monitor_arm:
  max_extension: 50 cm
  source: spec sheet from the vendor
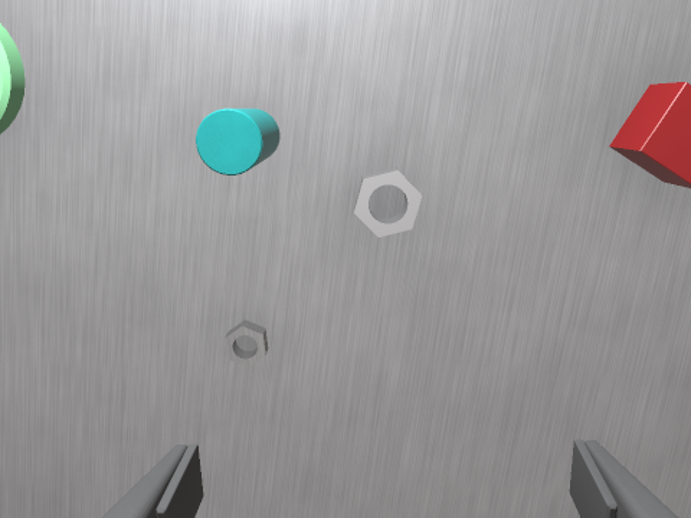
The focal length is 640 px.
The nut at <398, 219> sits 40.5 cm from the camera.
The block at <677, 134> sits 36.3 cm from the camera.
